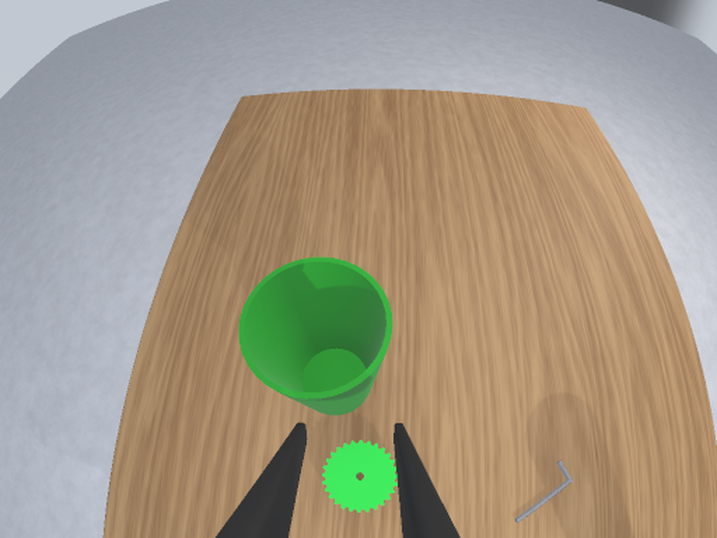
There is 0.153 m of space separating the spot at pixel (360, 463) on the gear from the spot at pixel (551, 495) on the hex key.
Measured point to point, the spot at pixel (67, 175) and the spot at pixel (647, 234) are 2.382 m apart.
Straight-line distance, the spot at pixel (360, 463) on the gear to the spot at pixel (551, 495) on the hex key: 0.153 m.
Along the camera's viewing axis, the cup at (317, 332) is 0.278 m out.
